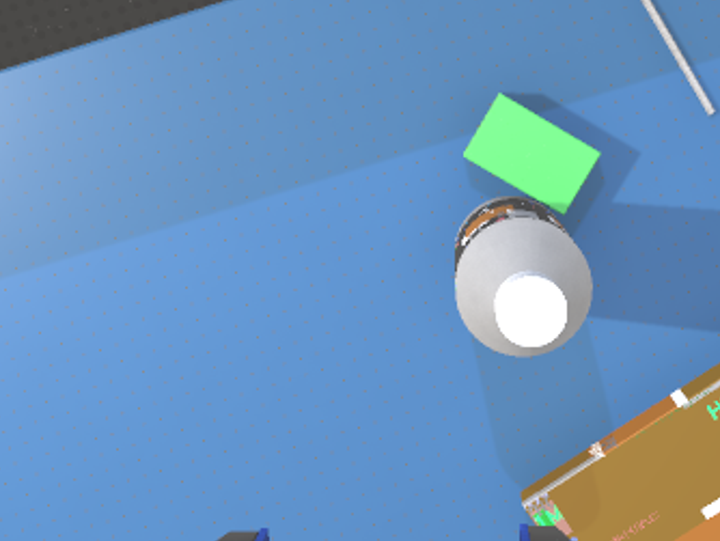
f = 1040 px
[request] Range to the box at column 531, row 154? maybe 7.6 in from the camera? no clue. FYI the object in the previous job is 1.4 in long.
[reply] 21.6 in
